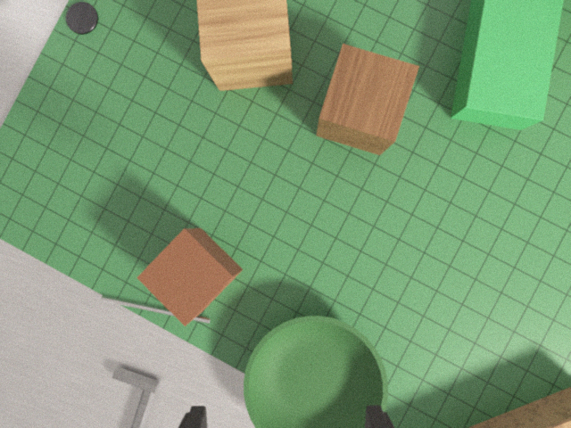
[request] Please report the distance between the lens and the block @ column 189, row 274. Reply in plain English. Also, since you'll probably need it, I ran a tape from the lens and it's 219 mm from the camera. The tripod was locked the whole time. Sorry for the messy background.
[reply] The distance between the lens and the block @ column 189, row 274 is 219 mm.
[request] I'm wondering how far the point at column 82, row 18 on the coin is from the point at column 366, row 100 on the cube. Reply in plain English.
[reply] A string stretched from the point at column 366, row 100 on the cube to the point at column 82, row 18 on the coin would measure 194 mm.
